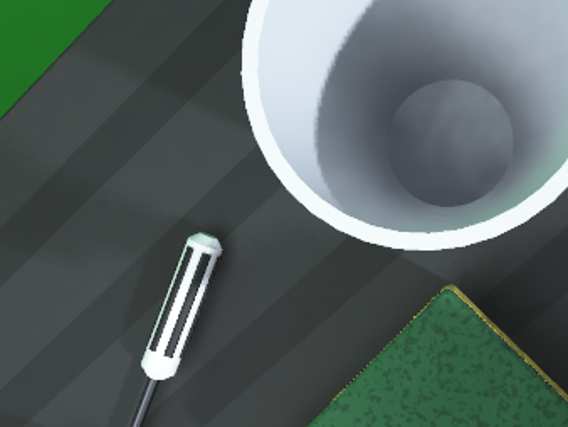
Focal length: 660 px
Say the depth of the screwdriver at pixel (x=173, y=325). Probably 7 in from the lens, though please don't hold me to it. I'd estimate 8.9 in.
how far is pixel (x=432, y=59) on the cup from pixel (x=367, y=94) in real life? Approximately 1 in.
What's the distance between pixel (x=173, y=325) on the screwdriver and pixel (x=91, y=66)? 3.8 in
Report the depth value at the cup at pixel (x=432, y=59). It's roughly 7.7 in from the lens.
